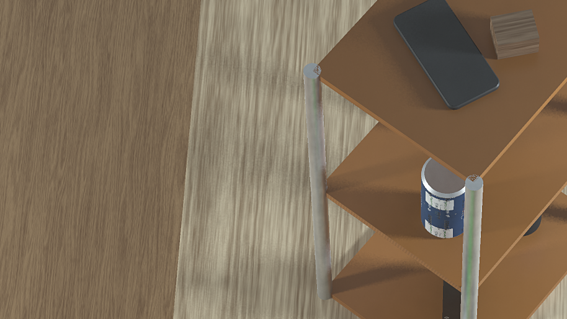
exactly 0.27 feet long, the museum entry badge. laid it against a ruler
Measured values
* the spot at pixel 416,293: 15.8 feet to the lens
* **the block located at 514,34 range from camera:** 13.6 feet
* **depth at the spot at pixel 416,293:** 15.8 feet
